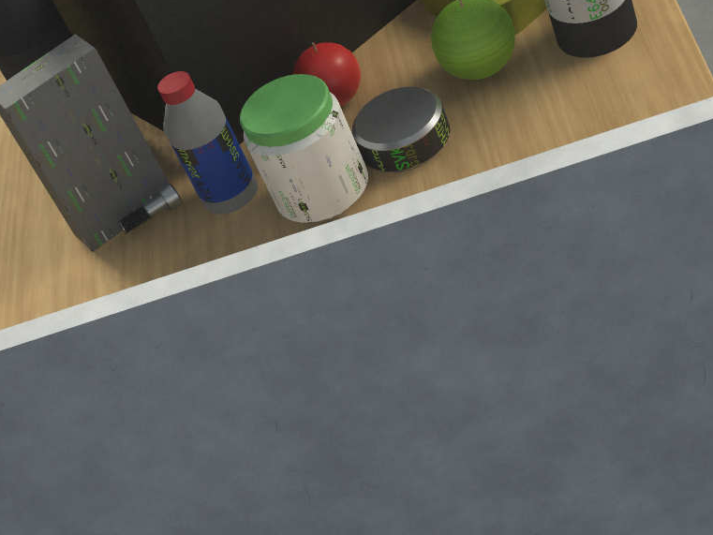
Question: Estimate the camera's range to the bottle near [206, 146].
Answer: Approx. 1.41 m

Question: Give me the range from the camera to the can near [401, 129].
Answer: Approx. 1.4 m

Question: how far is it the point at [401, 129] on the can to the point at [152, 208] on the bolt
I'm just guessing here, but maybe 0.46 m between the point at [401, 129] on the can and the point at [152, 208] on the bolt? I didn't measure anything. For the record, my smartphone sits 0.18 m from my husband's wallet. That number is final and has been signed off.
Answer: Approx. 0.25 m

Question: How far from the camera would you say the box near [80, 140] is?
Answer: Approx. 1.42 m

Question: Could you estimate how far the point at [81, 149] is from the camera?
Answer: Approx. 1.43 m

